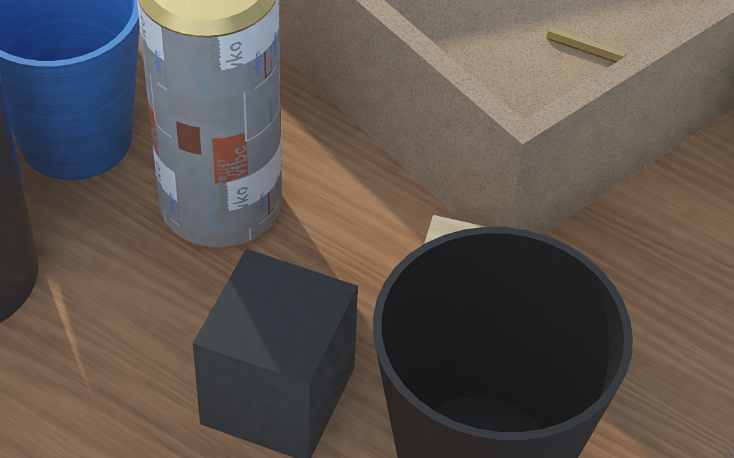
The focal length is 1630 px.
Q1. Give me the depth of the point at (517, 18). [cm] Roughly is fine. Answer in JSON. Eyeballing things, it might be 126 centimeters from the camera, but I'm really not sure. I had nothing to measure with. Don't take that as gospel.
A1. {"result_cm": 79}

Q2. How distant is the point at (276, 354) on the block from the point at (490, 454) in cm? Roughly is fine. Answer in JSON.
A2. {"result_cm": 9}

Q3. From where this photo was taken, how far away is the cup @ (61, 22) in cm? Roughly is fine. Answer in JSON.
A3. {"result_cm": 72}

